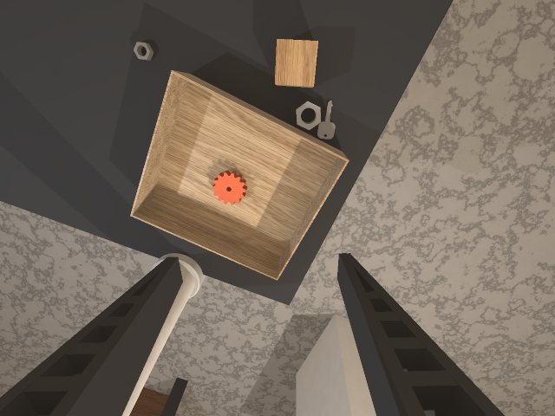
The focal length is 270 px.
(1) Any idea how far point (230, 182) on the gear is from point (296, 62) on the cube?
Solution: approximately 18.3cm
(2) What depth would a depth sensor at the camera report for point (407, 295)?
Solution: approximately 150.2cm
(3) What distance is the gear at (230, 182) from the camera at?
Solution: approximately 40.4cm
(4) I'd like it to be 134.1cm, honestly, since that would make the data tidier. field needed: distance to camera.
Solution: approximately 40.4cm
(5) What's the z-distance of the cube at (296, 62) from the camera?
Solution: approximately 31.3cm
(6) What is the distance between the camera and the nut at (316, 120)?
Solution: approximately 36.3cm
